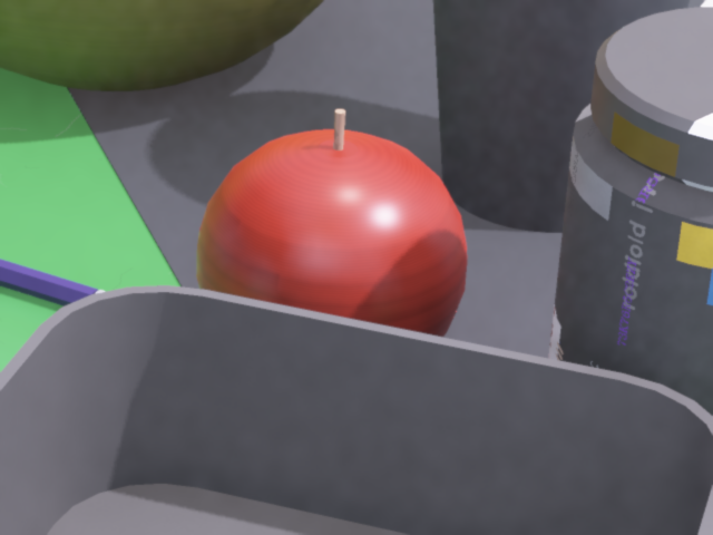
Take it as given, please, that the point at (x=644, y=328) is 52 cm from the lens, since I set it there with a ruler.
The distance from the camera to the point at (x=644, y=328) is 52 cm.
